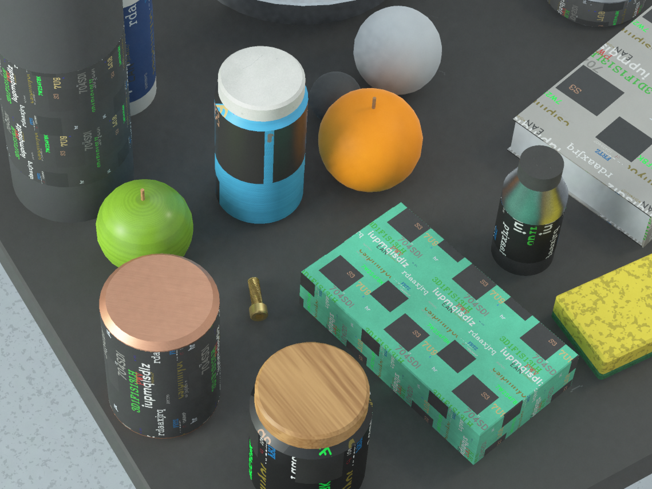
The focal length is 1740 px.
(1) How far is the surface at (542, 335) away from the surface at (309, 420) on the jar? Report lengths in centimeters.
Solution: roughly 19.7 cm
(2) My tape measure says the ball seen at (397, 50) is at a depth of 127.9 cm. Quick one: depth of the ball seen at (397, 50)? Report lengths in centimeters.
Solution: You said it's 127.9 cm.
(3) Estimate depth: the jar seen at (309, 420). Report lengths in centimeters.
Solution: That's 103.8 cm.
